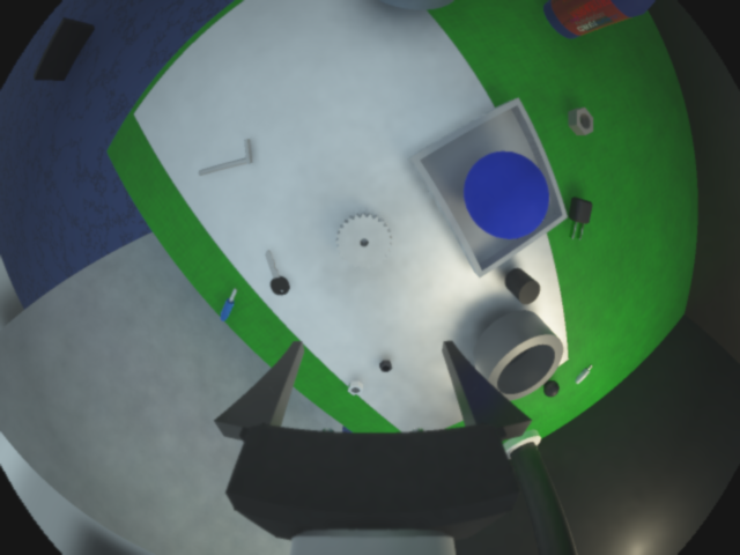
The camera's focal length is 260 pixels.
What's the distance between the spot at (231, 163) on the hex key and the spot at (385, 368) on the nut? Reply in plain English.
About 10.2 in, straight-line.
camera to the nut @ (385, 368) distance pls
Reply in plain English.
It's about 11 in away.
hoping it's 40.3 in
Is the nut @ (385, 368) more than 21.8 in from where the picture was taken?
no
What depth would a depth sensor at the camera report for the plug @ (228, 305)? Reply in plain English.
9.2 in.
